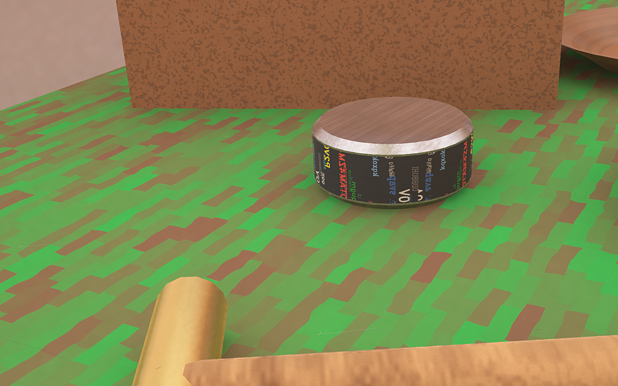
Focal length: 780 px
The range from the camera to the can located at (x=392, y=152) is 0.376 meters.
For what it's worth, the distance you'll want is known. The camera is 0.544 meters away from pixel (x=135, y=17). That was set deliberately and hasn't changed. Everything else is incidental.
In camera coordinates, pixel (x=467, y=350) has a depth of 0.238 meters.
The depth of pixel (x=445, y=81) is 0.524 meters.
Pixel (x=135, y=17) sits 0.544 meters from the camera.
